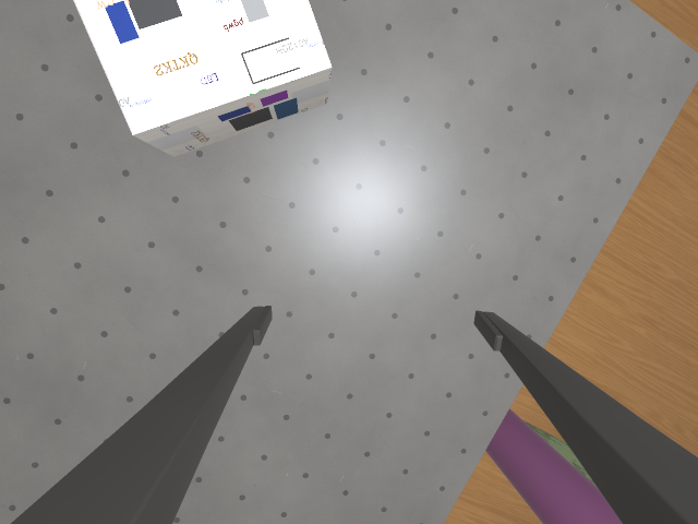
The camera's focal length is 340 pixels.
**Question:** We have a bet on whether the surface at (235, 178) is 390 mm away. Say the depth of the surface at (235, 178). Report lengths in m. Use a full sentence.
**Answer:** Relative to the camera, the surface at (235, 178) sits at a depth of 0.196 metres.

